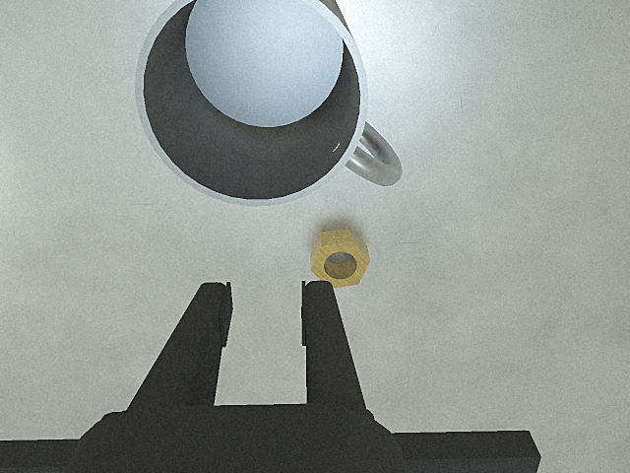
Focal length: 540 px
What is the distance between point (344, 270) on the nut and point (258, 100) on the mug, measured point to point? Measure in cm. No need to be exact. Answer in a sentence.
In the real scene, point (344, 270) on the nut and point (258, 100) on the mug are separated by 12 cm, point to point.
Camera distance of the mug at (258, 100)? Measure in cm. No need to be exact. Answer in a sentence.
The mug at (258, 100) sits 29 cm from the camera.
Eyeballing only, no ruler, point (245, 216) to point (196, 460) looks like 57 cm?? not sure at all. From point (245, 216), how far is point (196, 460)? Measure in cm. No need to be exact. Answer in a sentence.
The direct distance between point (245, 216) and point (196, 460) works out to 27 cm.
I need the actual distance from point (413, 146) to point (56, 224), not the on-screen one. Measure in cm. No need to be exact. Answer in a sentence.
The distance from point (413, 146) to point (56, 224) is 22 cm.
